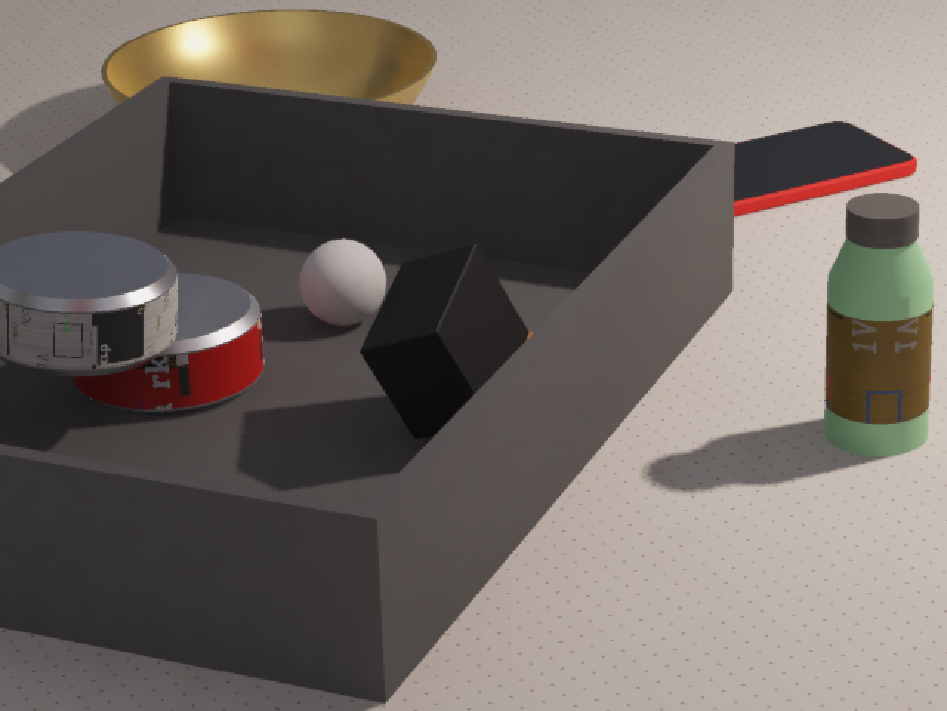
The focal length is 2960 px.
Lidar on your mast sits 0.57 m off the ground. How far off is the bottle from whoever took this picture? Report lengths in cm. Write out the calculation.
Physical size ≈ 11.0 cm
Endpoints: (876, 455), (882, 193)
Size in pixels = √((882 - 876)² + (455 - 193)²) = 262 px
Distance = focal length · physical size / size in pixels = 2960 · 11.0 / 262 = 124.3 cm
